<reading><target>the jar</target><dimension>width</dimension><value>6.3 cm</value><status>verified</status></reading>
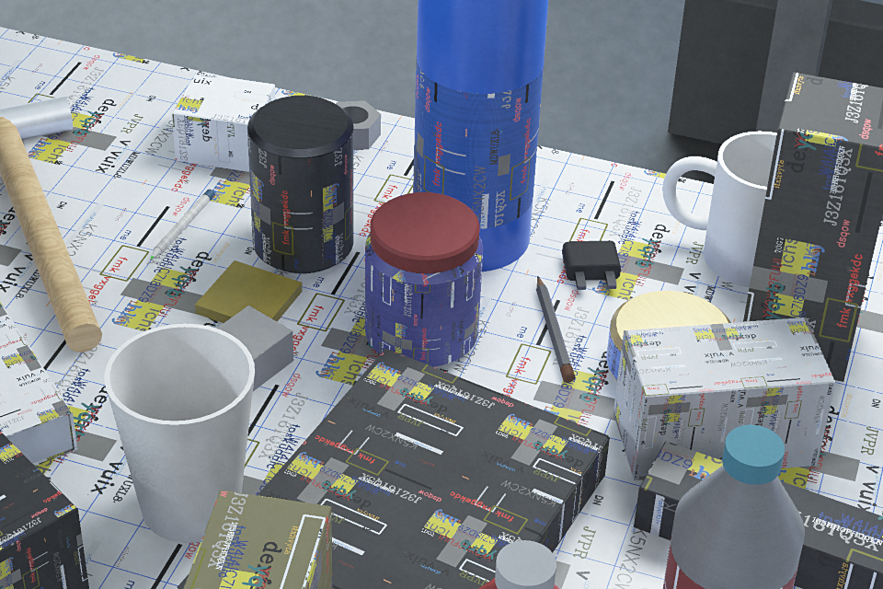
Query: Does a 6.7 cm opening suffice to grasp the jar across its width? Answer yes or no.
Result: Yes.
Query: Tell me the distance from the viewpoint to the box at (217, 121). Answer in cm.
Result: Depth: 114.7 cm.
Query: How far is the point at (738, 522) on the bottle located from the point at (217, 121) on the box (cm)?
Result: Straight line: 50.2 cm.
